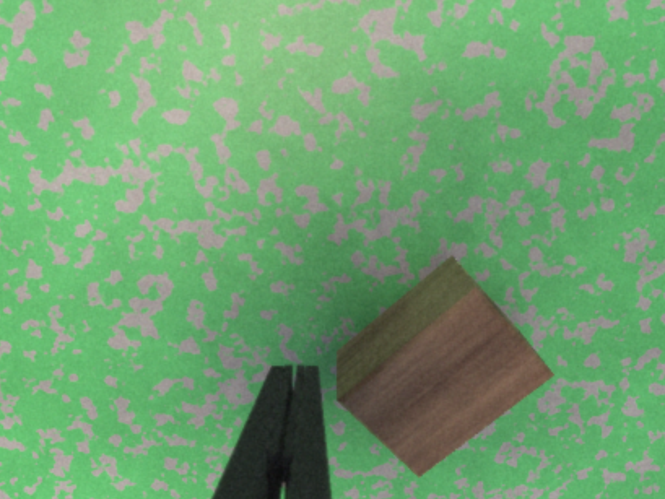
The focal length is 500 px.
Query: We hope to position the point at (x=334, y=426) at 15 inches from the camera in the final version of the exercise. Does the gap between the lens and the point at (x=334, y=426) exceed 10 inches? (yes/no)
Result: no
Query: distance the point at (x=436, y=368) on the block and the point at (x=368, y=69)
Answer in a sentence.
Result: They're about 3.3 inches apart.
